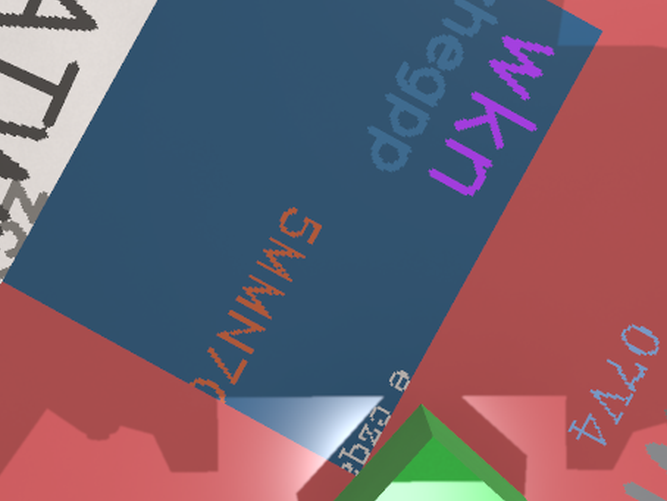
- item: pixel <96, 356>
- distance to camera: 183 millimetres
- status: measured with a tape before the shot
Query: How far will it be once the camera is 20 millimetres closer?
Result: 163 millimetres
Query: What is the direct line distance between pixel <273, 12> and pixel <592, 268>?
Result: approximately 93 millimetres
